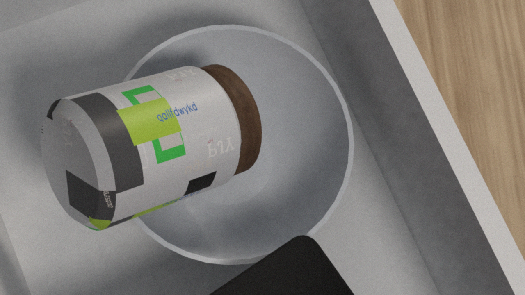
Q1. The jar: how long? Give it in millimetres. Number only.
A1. 120

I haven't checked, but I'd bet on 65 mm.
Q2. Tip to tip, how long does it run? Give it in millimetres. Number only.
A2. 120

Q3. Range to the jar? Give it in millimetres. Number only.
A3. 429

